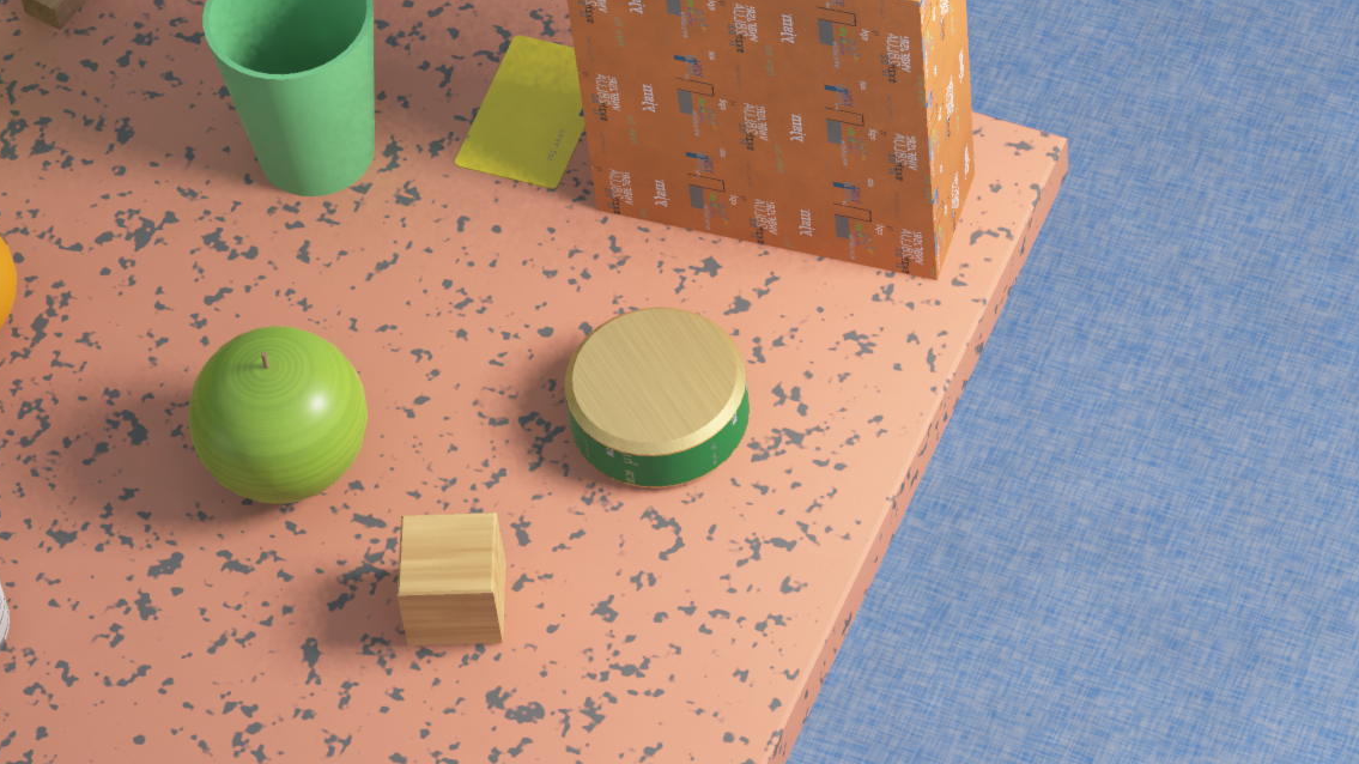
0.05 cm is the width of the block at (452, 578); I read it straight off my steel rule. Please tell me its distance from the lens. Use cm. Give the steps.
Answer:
0.05 cm can't be right, so I'll go by the picture.
Actual size ~ 4.8 cm
Opposite edges: (398, 578), (504, 578)
Size in pixels = 504 - 398 = 106 px
Focal length ~ 5340 px
Distance = focal length * actual size / size in pixels = 5340 * 4.8 / 106 = 241.8 cm
